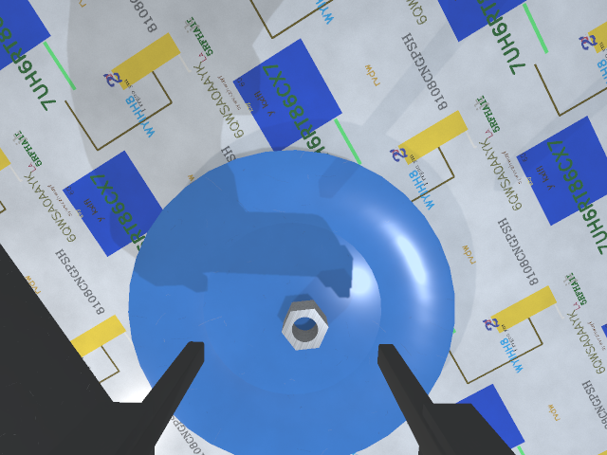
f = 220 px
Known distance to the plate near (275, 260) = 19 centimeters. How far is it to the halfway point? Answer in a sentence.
Going by the figure you gave, it's 9.5 centimeters.
